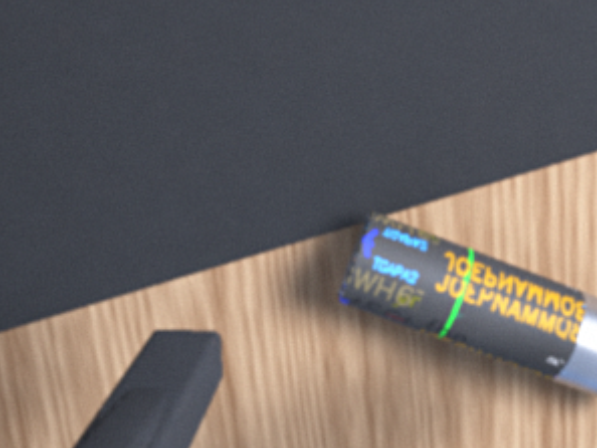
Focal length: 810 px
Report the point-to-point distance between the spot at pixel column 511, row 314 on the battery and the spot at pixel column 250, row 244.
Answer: 5.5 centimeters.
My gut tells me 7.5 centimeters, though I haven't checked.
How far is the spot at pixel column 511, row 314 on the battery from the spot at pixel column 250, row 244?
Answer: 5.5 centimeters.
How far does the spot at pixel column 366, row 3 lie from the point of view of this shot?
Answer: 14.8 centimeters.
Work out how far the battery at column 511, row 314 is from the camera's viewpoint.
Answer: 14.6 centimeters.
